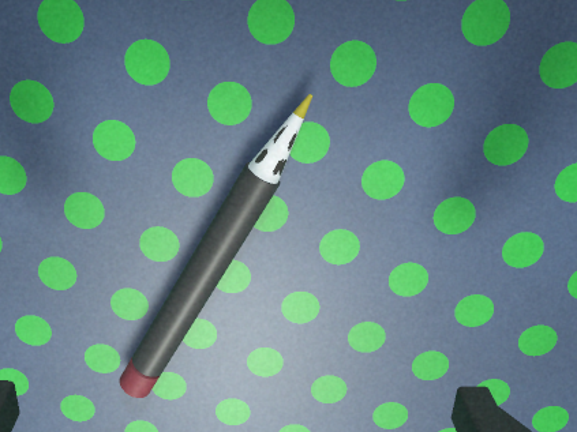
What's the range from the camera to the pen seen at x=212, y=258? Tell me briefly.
I'd say 14.1 cm.

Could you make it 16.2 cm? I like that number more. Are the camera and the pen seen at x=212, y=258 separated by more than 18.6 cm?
No.

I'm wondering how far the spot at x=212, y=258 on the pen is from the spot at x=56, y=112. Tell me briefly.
roughly 4.9 cm

